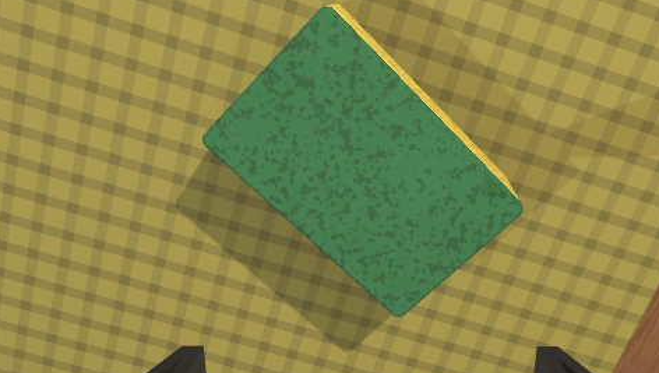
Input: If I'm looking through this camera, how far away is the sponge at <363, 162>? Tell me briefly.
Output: Along the camera's viewing axis, the sponge at <363, 162> is 223 millimetres out.
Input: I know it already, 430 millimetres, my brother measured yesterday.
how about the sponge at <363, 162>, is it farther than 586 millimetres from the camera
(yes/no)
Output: No.
